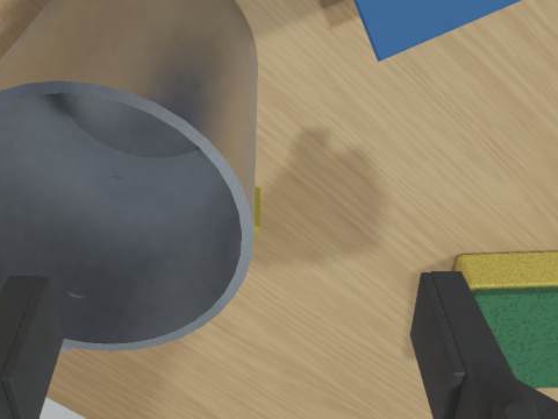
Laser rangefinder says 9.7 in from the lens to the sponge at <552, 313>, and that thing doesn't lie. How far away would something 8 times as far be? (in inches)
77.6
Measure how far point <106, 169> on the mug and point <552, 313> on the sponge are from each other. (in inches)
6.5
